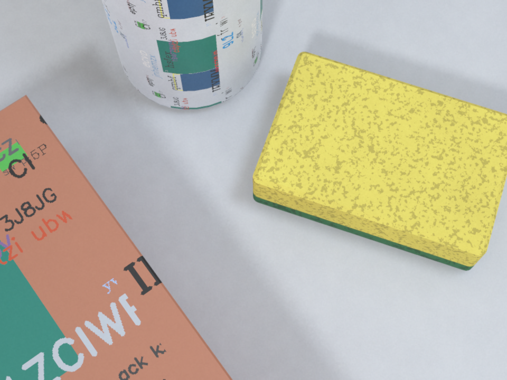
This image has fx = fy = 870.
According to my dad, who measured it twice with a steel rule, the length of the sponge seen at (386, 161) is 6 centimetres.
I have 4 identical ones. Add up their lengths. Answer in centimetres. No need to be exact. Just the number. 24
